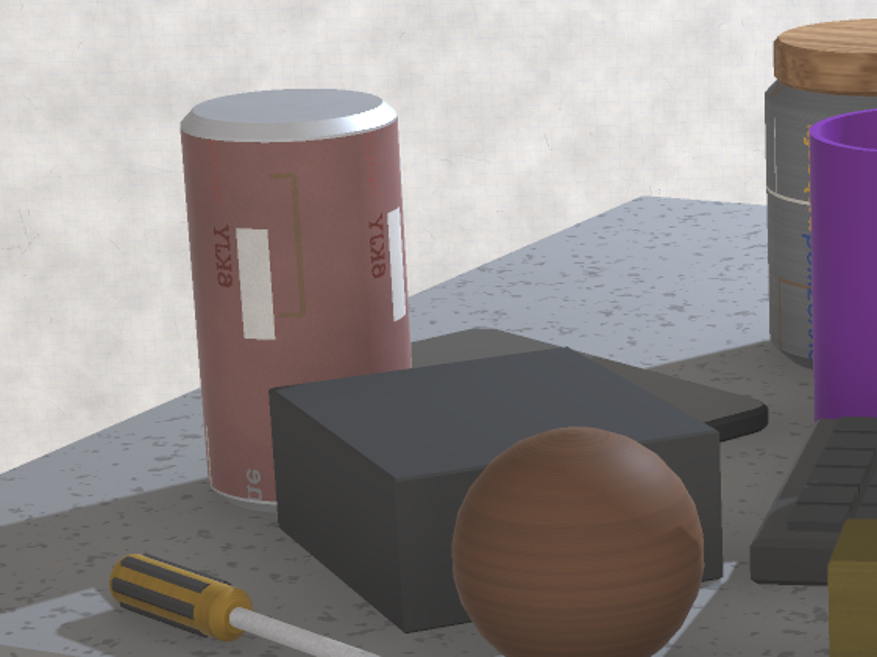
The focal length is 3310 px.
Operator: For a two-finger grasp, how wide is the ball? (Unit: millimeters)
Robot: The span of the ball from edge to edge is 65 millimeters.
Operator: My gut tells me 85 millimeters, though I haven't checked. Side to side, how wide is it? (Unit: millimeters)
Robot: Edge to edge, the ball spans 65 millimeters.
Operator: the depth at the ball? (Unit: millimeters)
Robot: The range from the camera to the ball is 841 millimeters.
